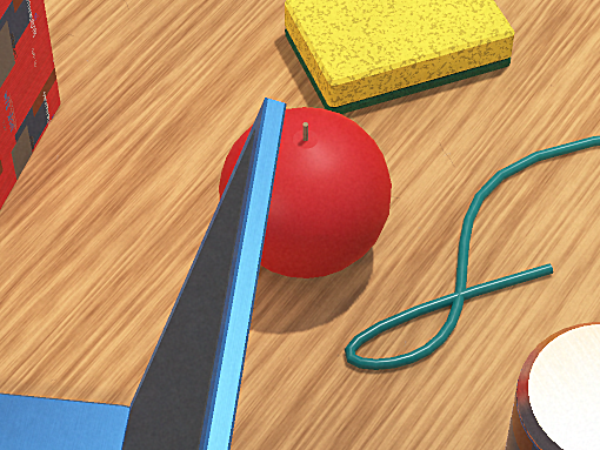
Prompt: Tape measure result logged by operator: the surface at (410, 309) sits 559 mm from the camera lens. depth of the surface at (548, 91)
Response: 629 mm.

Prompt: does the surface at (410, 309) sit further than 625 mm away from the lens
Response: No.

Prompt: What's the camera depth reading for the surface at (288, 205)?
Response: 533 mm.

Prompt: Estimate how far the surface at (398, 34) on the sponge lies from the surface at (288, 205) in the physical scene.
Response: 118 mm.

